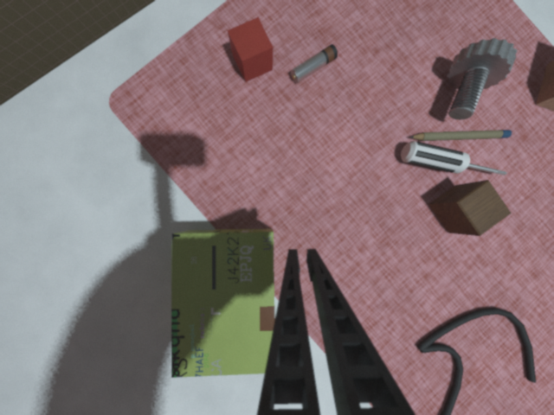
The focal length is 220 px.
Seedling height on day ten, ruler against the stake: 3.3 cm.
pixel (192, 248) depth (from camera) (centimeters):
18.1
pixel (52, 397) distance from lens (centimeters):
21.1
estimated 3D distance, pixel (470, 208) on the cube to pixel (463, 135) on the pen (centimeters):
8.6
